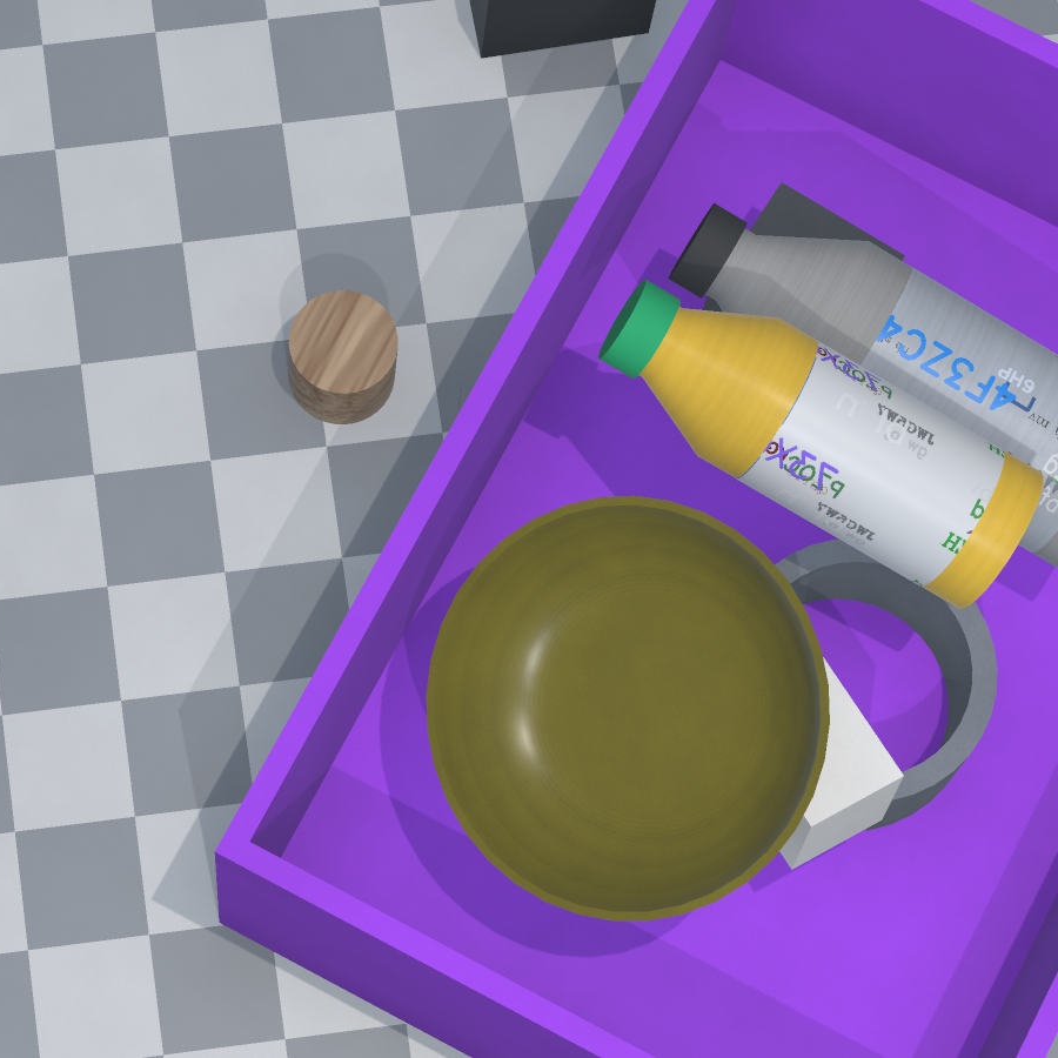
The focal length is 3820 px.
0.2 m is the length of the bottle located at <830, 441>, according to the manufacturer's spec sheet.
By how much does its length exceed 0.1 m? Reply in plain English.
That would be 0.1 m.

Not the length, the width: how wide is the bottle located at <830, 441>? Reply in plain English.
The width across the bottle located at <830, 441> works out to 0.07 m.

